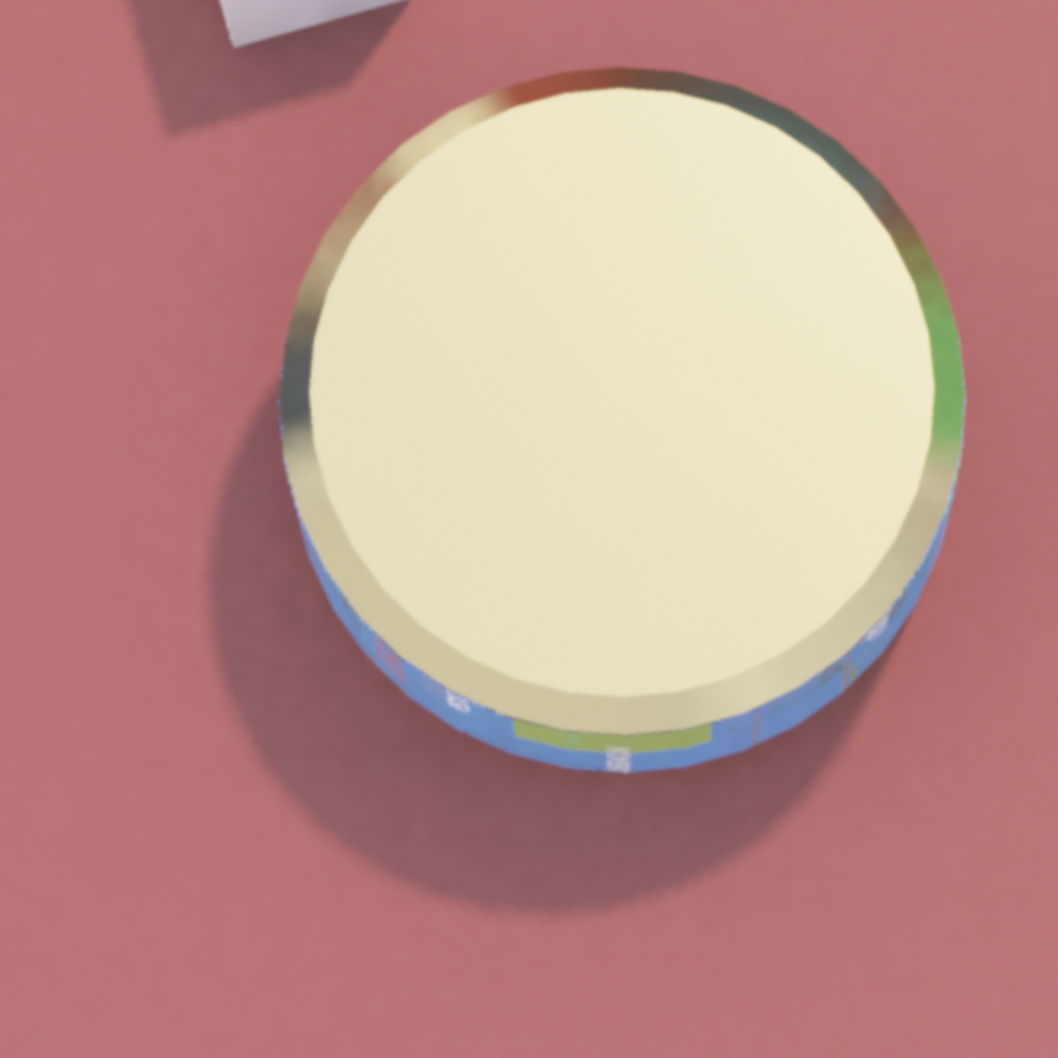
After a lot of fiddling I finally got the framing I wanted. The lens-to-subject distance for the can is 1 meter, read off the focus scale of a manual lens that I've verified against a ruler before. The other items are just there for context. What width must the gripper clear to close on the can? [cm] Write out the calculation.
Depth = 100.0 cm (from the question)
Opposite edges: (279, 393), (961, 445)
Apparent span = √((961 - 279)² + (445 - 393)²) = 684 px
Focal length ≈ 6950 px
True span = depth × apparent span / focal length = 100.0 × 684 / 6950 = 9.8 cm
